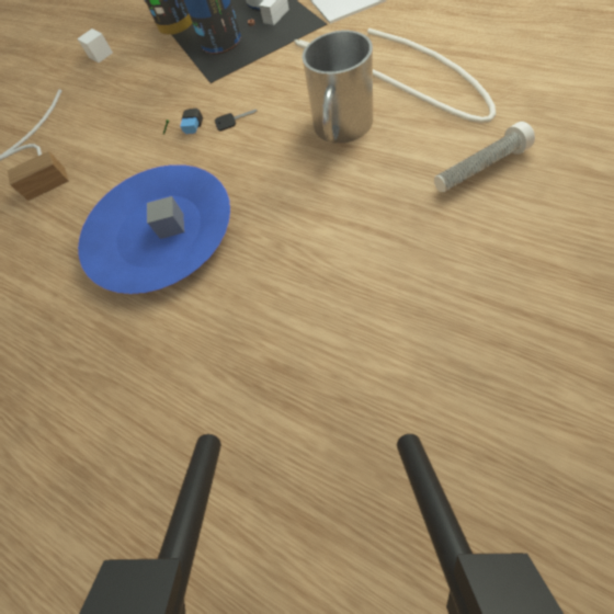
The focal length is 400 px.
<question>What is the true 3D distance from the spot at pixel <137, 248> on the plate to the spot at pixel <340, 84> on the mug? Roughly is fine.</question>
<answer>29 centimetres.</answer>
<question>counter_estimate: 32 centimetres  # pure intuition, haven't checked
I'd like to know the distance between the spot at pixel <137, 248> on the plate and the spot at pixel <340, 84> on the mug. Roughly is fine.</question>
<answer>29 centimetres.</answer>
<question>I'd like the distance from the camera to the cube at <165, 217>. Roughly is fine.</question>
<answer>44 centimetres.</answer>
